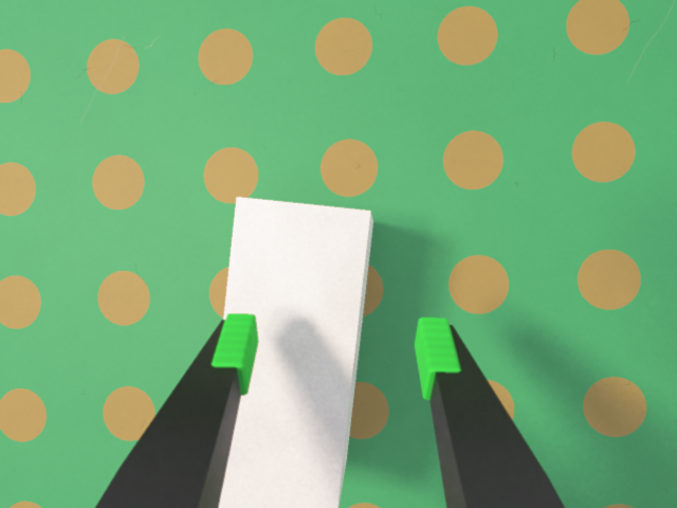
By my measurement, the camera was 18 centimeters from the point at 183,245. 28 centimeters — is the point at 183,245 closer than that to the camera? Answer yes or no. yes
